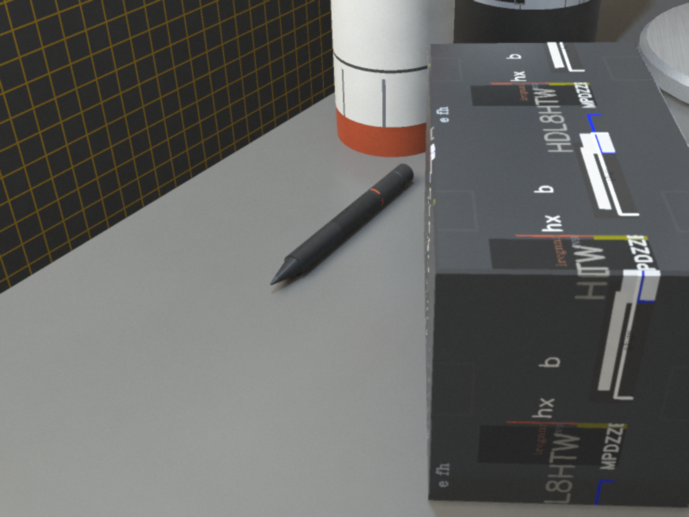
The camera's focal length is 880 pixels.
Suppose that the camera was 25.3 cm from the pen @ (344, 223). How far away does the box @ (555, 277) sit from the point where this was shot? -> 14.4 cm from the camera.
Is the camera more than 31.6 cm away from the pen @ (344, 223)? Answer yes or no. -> no
